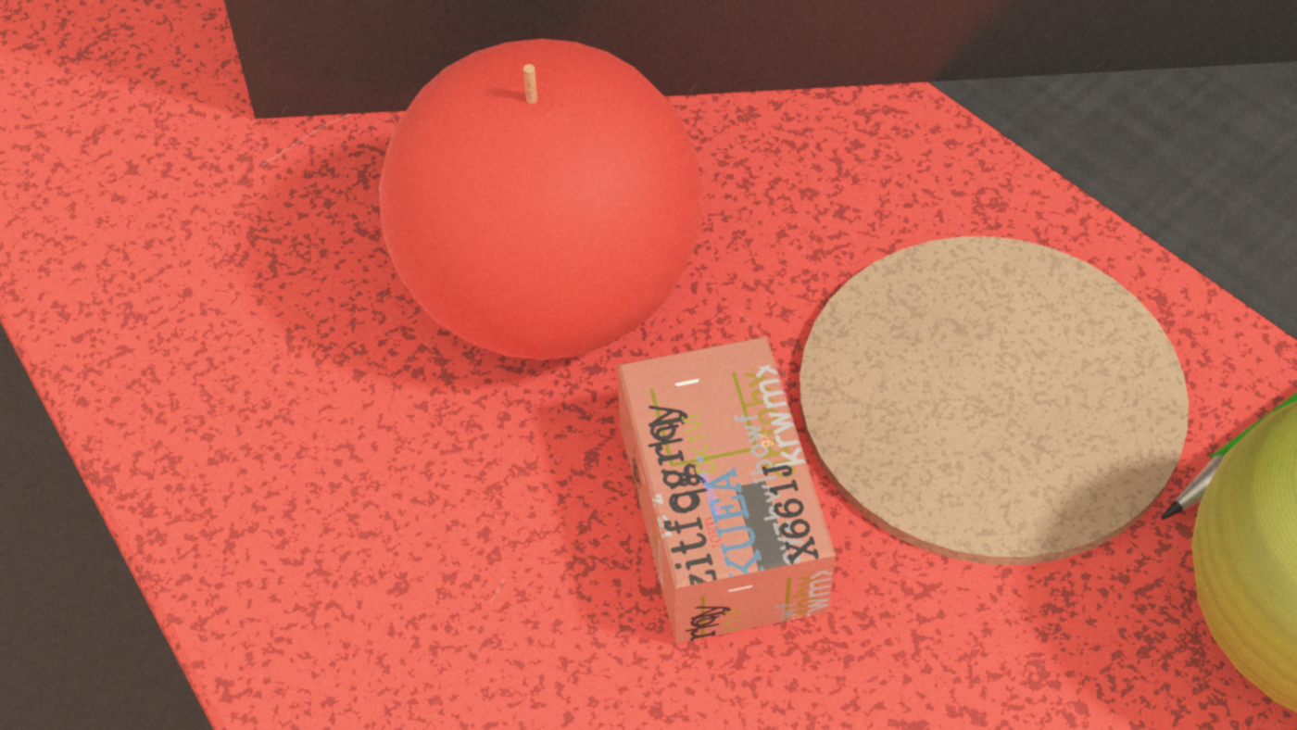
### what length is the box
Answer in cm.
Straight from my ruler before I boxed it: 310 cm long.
310 cm can't be right. It looks like about 6.6 cm.

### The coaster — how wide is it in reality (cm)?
9.4 cm.

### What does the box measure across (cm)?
3.9 cm.

